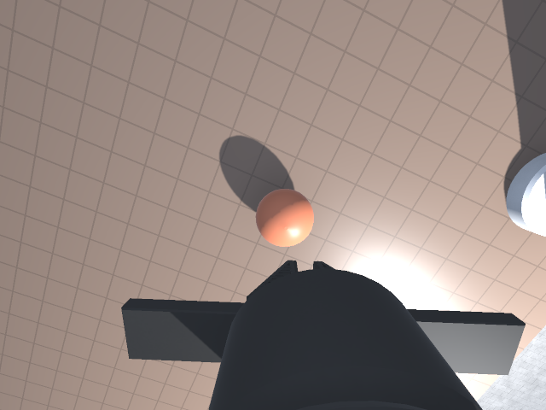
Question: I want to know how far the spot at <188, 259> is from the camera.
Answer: 285 millimetres

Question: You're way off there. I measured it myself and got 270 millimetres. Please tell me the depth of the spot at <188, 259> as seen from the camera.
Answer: 270 millimetres

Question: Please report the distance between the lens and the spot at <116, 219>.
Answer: 257 millimetres

